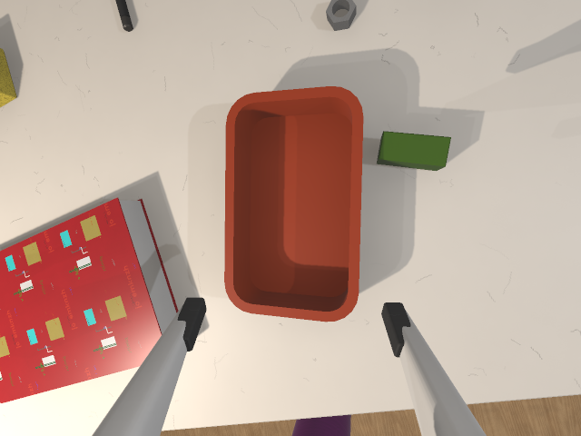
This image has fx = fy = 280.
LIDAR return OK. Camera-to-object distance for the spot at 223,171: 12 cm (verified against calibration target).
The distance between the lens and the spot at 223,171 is 12 cm.
